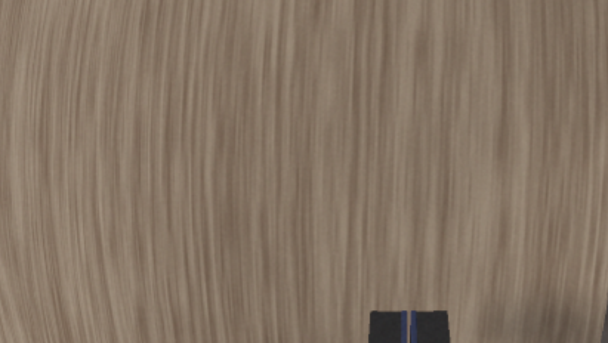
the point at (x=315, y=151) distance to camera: 172 millimeters
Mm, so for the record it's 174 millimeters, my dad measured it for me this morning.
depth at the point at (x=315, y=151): 174 millimeters
